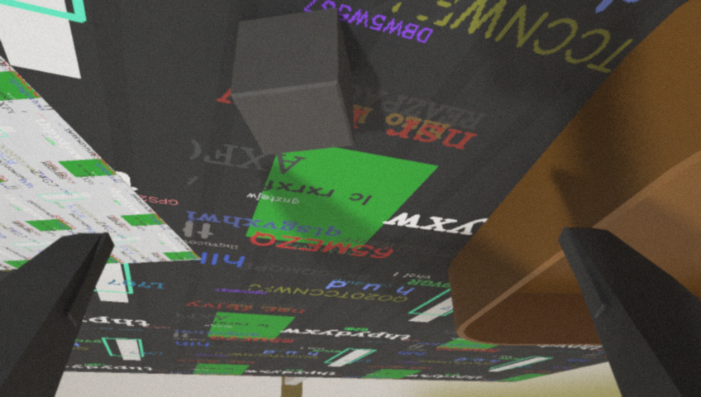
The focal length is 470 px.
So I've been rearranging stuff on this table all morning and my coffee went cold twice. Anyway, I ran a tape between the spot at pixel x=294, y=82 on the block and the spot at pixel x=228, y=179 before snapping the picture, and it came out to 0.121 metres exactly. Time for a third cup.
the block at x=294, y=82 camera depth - 0.14 metres
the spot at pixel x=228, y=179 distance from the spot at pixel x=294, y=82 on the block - 0.121 metres
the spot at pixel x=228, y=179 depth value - 0.248 metres
